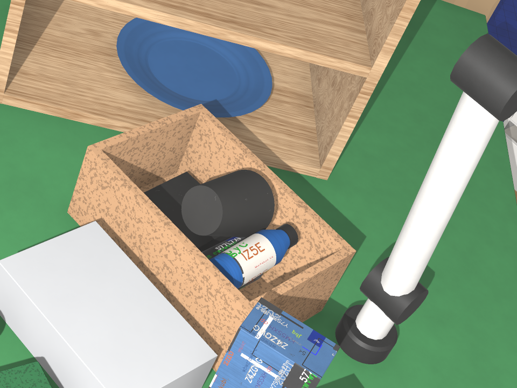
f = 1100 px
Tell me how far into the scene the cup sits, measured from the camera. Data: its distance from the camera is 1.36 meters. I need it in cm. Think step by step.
Distance ≈ 136.0 cm (as stated)
So the depth is 136.0 cm.
